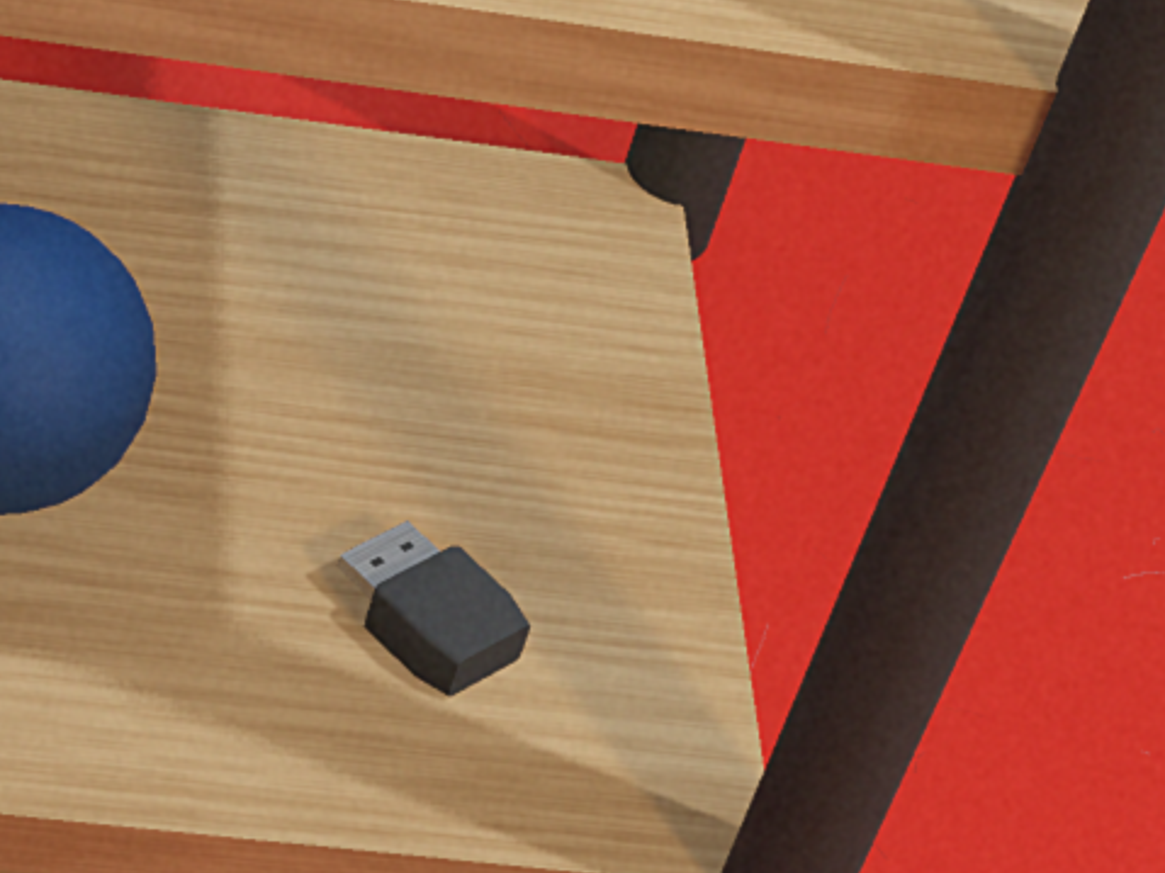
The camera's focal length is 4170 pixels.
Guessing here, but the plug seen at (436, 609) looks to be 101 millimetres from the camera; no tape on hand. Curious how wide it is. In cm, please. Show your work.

Distance ≈ 62.1 cm
Edge pixels: (387, 649), (475, 562)
Size in the image = sqrt((475 - 387)^2 + (649 - 562)^2) = 124 px
True size = distance * size in the image / focal length = 62.1 * 124 / 4170 = 1.8 cm
